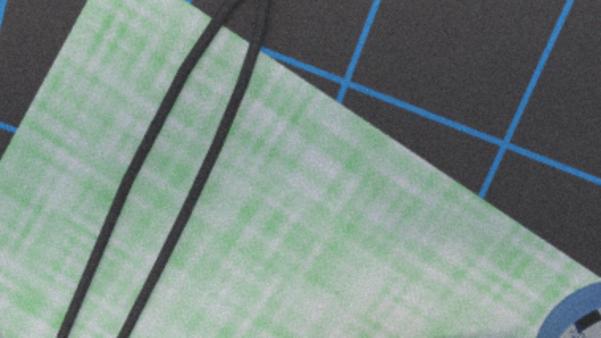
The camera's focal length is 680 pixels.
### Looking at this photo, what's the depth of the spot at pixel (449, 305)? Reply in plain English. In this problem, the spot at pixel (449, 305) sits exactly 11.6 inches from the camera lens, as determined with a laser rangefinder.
According to the information above, 11.6 inches.

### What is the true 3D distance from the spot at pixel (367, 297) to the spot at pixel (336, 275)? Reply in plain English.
0.7 inches

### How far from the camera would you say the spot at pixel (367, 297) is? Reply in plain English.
11.7 inches from the camera.

